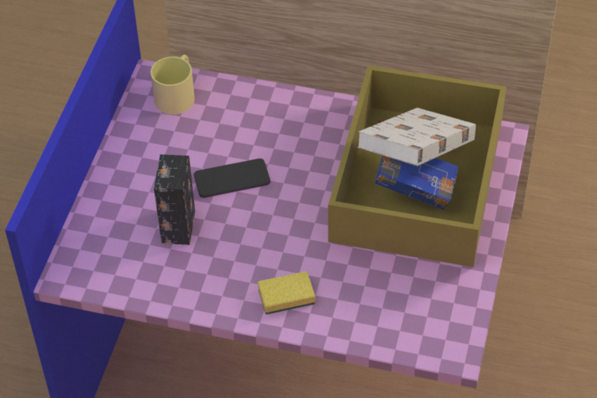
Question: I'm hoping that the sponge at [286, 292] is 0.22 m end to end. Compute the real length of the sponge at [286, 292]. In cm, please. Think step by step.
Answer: Distance from the camera ≈ 284.8 cm
Edge pixels: (260, 298), (311, 287)
Size in the image = sqrt((311 - 260)^2 + (298 - 287)^2) = 52 px
Focal length ≈ 1450 px
Real size = distance from the camera * size in the image / focal length = 284.8 * 52 / 1450 = 10.2 cm
